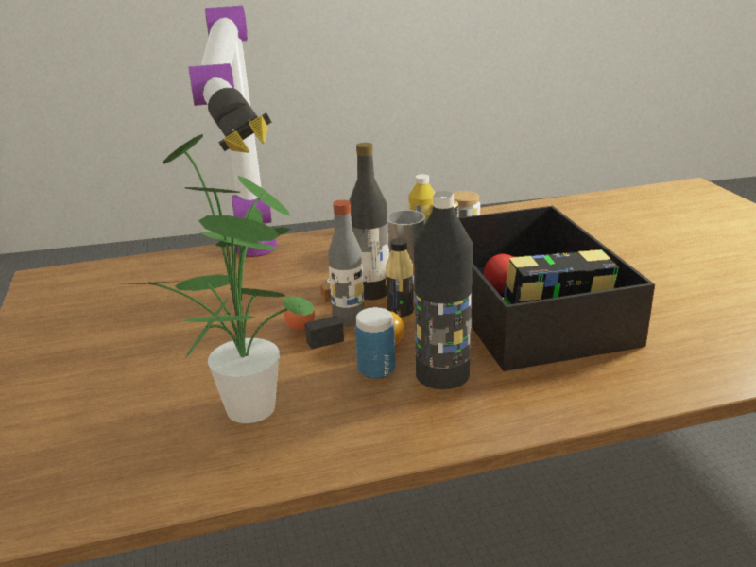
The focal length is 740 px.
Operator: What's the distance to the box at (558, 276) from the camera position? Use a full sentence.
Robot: The z-distance from the camera to the box at (558, 276) is 1.237 m.
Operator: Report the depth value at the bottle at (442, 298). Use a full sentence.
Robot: Relative to the camera, the bottle at (442, 298) sits at a depth of 1.1 m.
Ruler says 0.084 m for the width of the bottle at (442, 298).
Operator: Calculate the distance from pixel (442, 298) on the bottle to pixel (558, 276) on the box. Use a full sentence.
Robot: Pixel (442, 298) on the bottle and pixel (558, 276) on the box are 0.249 m apart.
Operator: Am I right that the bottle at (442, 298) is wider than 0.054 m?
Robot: Yes.
